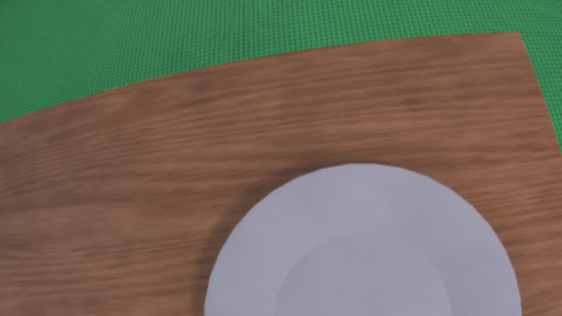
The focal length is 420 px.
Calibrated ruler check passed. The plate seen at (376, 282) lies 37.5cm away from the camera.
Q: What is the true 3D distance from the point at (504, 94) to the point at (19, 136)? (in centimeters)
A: It comes to 65cm.
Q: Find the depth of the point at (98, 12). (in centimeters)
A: It's 228.2cm away.
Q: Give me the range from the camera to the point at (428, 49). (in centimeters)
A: The camera is 46.3cm from the point at (428, 49).
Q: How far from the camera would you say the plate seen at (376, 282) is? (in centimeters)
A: 37.5cm, going by the figure you gave.
